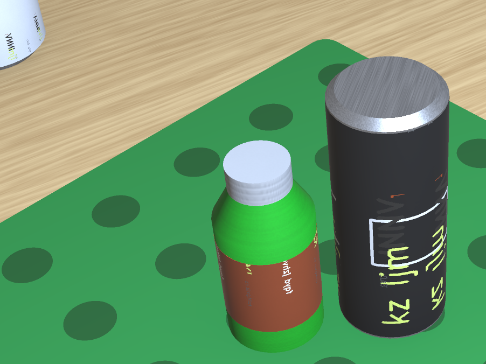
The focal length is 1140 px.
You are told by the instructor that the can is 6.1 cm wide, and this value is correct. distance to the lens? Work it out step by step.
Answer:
Real size = 6.1 cm (your figure)
Endpoints: (331, 197), (447, 197)
Apparent size = 447 - 331 = 116 px
Distance from the camera = focal length * real size / apparent size = 1140 * 6.1 / 116 = 59.9 cm
